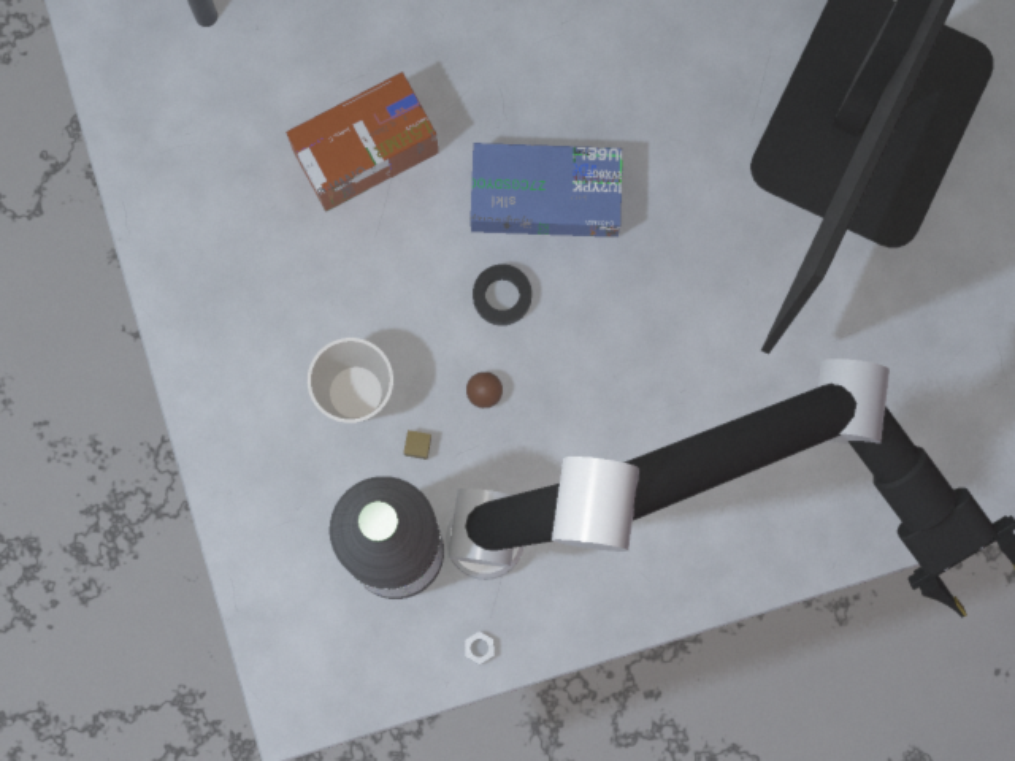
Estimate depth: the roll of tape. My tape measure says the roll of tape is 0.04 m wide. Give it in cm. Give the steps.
Physical span = 4.0 cm (your figure)
Edges: (473, 295), (530, 295)
Apparent span = 530 - 473 = 57 px
Focal length ≈ 2230 px
Depth = focal length · physical span / apparent span = 2230 · 4.0 / 57 = 156.5 cm
